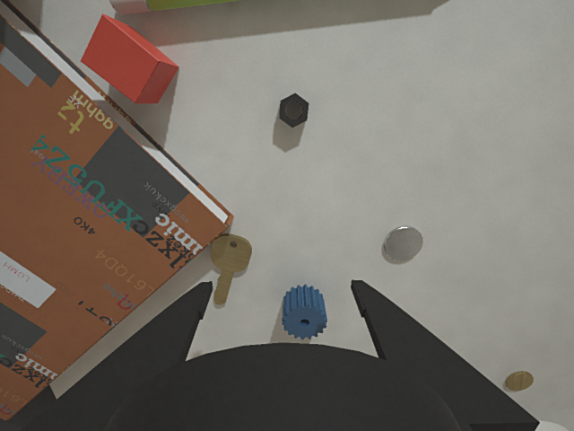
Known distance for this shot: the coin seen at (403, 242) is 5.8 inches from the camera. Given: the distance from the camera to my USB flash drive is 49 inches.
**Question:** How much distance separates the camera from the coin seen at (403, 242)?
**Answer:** 5.8 inches

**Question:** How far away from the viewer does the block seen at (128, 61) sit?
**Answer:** 3.9 inches

